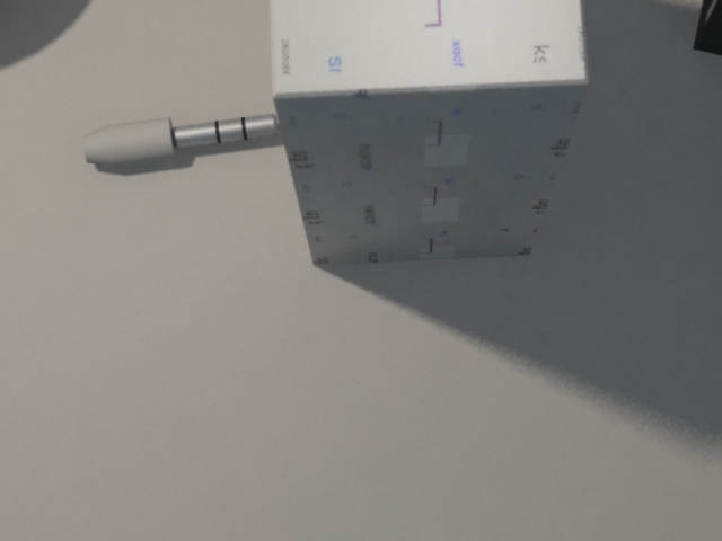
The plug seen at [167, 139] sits 20.1 inches from the camera.
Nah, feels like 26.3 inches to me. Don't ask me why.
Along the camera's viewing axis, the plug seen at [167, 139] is 20.1 inches out.
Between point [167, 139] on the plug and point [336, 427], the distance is 3.7 inches.
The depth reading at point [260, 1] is 20.9 inches.
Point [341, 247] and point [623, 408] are 3.6 inches apart.
